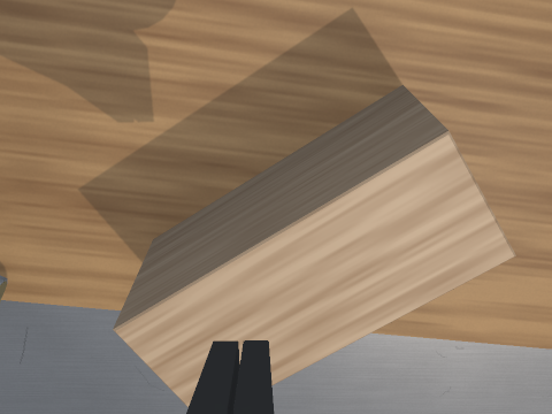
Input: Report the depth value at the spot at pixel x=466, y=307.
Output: 211 mm
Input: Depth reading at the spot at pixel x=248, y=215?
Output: 160 mm
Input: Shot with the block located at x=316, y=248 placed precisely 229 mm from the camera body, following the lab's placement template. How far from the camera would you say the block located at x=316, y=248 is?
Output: 229 mm
